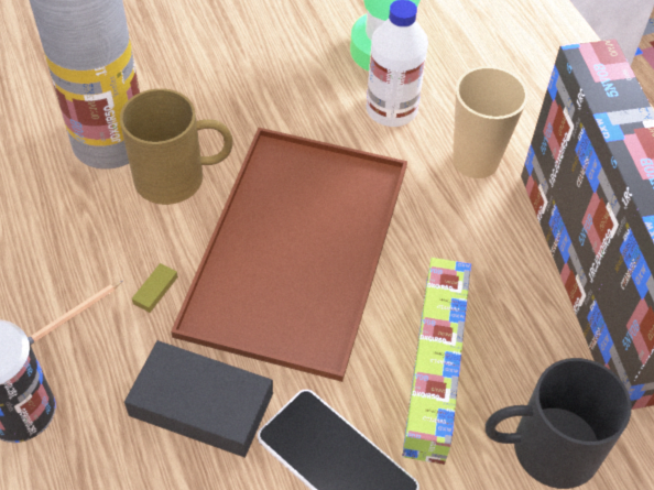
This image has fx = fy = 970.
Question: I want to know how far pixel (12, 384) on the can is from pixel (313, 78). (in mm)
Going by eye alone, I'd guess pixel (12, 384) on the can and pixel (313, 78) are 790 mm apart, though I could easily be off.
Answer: 549

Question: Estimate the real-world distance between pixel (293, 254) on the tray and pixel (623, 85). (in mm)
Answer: 376

